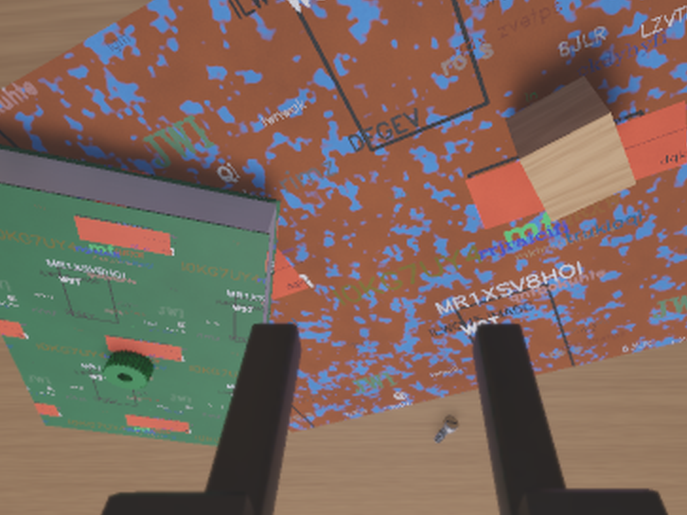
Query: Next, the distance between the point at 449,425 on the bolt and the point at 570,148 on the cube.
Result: Approx. 238 mm
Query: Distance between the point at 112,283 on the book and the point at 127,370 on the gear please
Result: Approx. 58 mm
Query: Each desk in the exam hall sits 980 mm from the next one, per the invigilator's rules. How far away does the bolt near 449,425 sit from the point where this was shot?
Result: Approx. 343 mm
